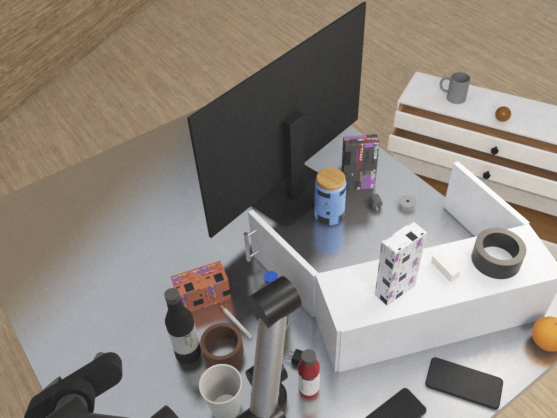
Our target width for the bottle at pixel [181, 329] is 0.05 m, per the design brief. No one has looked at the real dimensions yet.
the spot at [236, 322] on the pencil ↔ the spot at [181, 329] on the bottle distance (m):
0.19
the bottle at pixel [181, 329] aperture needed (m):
0.06
